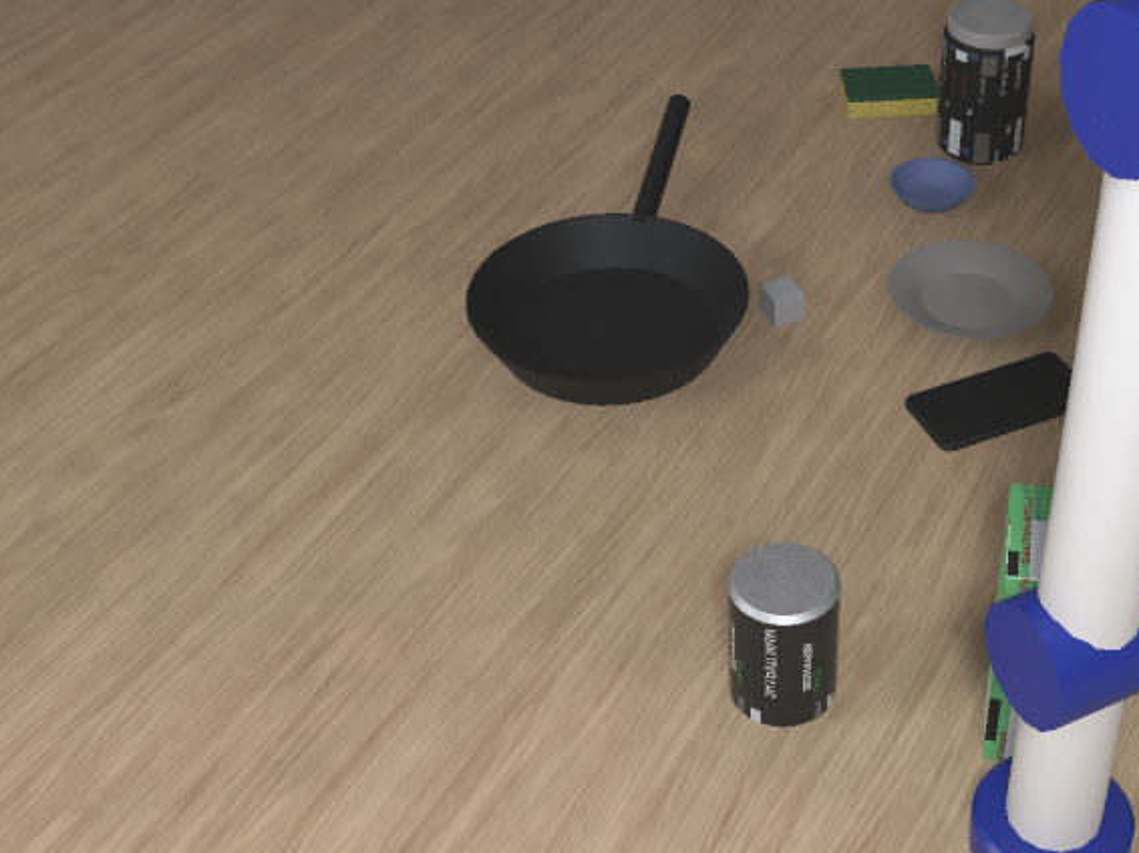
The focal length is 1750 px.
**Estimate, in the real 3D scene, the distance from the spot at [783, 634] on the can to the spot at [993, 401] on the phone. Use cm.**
About 39 cm

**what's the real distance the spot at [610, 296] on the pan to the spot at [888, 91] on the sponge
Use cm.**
About 42 cm

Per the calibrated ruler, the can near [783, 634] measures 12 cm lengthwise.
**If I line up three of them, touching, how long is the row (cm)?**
36 cm

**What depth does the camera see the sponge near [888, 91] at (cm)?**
About 173 cm

